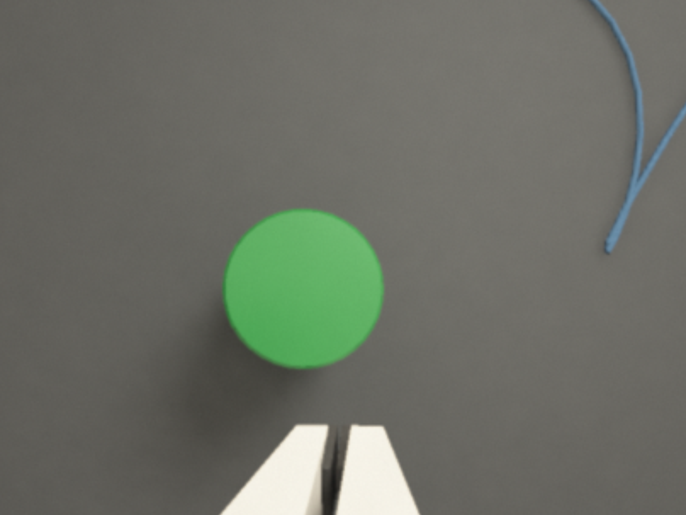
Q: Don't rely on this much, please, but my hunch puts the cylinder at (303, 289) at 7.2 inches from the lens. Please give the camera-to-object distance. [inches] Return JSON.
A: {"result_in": 7.8}
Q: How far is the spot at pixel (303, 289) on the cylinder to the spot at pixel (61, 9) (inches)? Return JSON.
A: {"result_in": 6.5}
